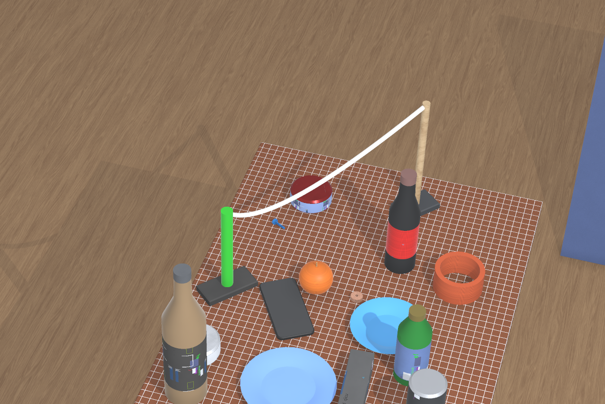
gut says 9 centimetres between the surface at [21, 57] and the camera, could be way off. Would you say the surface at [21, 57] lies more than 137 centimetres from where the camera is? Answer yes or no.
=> Yes
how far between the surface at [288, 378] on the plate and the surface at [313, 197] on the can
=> 45 centimetres
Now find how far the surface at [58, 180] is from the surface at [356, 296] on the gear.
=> 179 centimetres
